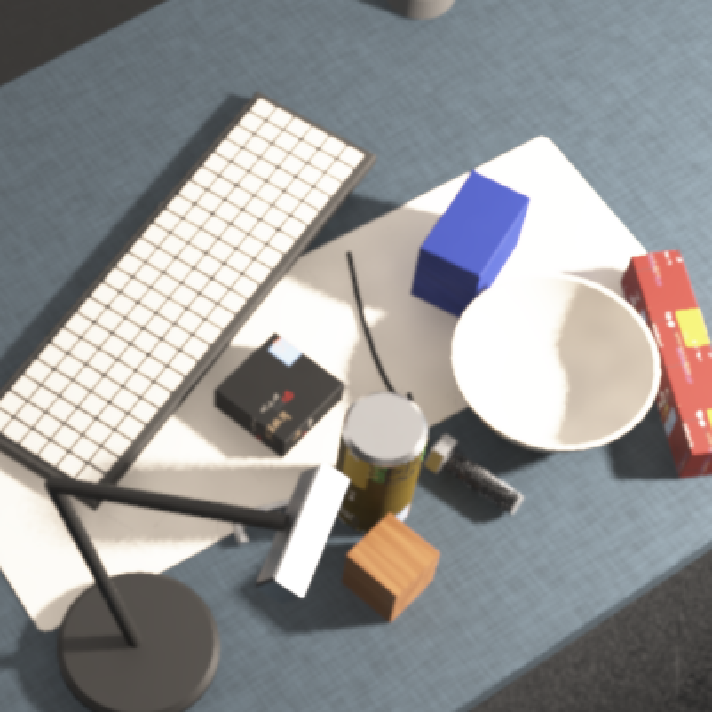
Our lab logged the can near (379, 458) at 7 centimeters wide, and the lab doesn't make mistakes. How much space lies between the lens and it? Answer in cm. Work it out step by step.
Physical size = 7.0 cm, as given
Opposite edges: (338, 452), (417, 472)
Size in the image = √((417 − 338)² + (472 − 452)²) = 81 px
Focal length ≈ 1900 px
Depth = focal length × physical size / size in the image = 1900 × 7.0 / 81 = 164.2 cm
